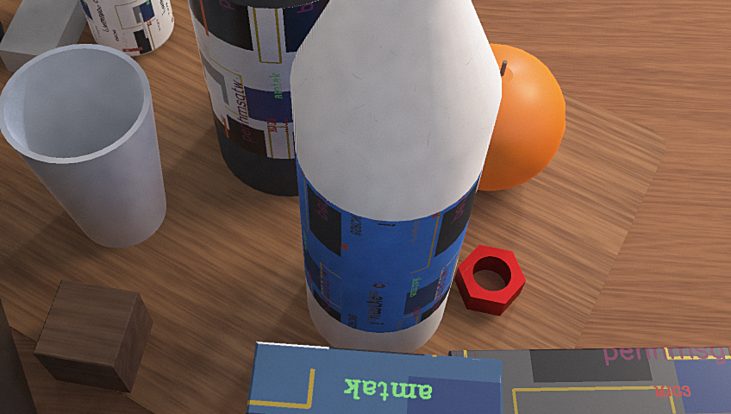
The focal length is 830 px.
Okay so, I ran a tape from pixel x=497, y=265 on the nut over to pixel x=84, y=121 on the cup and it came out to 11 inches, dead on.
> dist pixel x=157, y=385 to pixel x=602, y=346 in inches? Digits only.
11
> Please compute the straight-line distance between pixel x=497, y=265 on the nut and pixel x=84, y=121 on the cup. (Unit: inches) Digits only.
11
